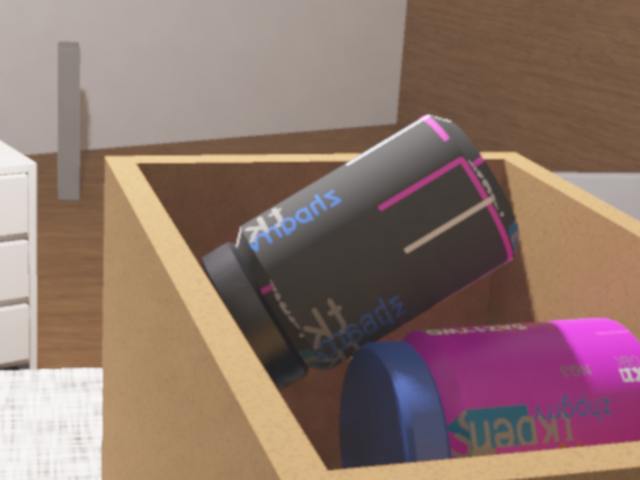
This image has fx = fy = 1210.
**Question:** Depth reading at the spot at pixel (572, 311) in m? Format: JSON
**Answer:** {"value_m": 0.52}

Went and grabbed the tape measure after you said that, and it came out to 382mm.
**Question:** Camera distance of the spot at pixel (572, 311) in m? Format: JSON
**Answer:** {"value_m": 0.382}

